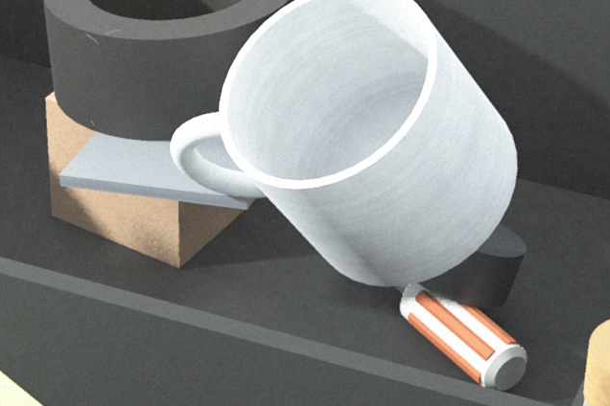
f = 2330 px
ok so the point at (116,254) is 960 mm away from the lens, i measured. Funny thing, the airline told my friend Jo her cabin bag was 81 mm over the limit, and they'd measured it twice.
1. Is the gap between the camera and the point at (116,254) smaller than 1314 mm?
Yes.
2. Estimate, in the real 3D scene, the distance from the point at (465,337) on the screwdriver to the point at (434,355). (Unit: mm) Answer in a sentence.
The Euclidean distance from the point at (465,337) on the screwdriver to the point at (434,355) measures 25 mm.
